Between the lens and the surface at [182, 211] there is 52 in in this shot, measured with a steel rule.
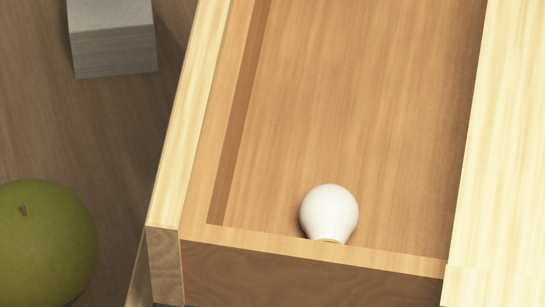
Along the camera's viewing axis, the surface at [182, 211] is 52 in out.
